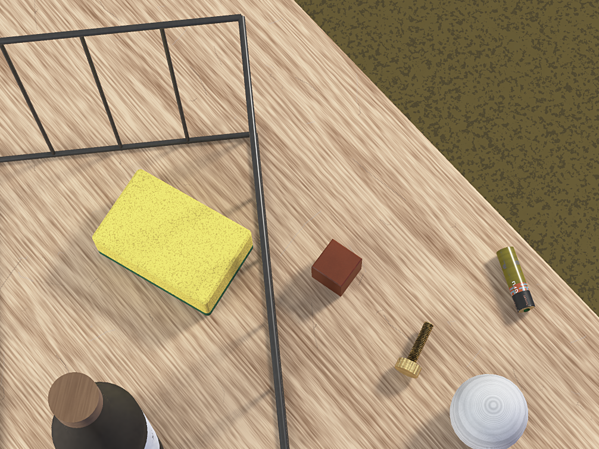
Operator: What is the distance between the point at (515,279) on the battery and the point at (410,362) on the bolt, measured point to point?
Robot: roughly 106 mm
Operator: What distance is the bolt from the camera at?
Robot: roughly 1036 mm
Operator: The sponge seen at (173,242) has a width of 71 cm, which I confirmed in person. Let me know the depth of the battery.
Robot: roughly 1062 mm
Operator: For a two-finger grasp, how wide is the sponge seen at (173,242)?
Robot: I think there's been a mix-up: it looks like 71 mm, not 71 cm.
